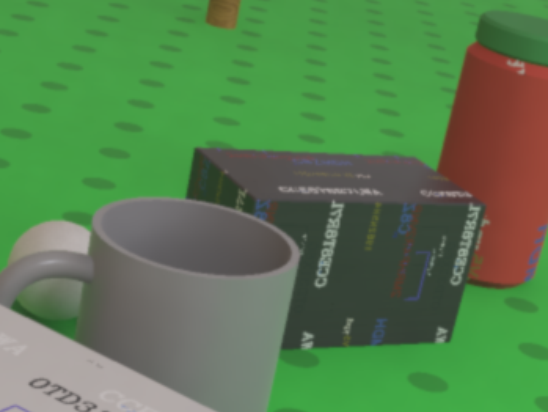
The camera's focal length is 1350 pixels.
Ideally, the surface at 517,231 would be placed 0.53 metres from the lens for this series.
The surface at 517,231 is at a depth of 0.72 metres.
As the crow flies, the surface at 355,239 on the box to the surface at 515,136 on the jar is 0.14 metres.
